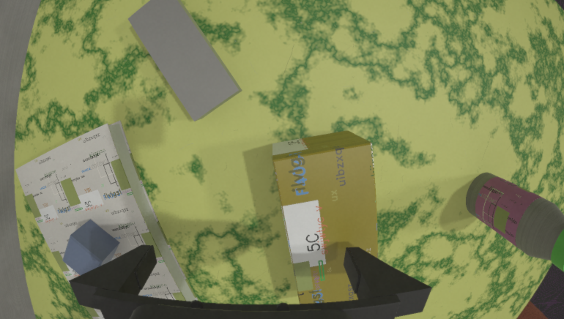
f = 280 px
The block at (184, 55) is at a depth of 15.9 centimetres.
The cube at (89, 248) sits 15.9 centimetres from the camera.
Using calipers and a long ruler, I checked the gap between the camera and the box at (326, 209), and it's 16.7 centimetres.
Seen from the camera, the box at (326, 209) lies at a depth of 16.7 centimetres.
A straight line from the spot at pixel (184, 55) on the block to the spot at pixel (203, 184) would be 10.2 centimetres long.
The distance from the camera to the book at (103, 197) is 19.7 centimetres.
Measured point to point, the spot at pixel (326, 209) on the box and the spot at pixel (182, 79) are 12.9 centimetres apart.
